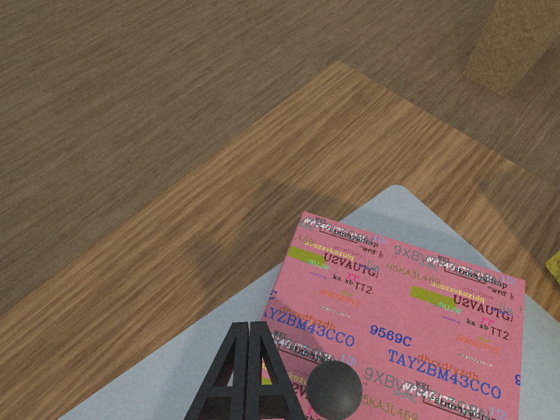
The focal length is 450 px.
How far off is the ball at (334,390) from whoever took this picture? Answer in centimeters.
22.5 centimeters
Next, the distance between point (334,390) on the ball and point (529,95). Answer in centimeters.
157.6 centimeters
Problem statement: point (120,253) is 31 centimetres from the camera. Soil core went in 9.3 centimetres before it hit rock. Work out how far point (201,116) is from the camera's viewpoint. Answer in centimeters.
137 centimeters
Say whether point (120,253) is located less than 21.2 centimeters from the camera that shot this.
no
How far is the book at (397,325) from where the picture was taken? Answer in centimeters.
27.2 centimeters
